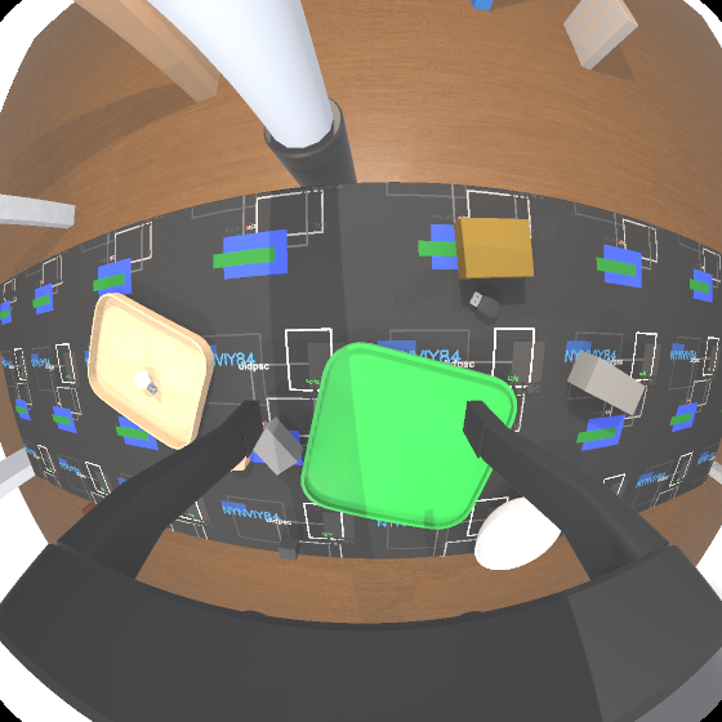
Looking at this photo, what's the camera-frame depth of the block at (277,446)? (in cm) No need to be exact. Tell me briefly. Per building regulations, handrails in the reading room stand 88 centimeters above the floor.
Somewhere near 33 centimeters.
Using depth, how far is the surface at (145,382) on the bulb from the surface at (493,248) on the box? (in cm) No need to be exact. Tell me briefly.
About 44 centimeters, straight-line.
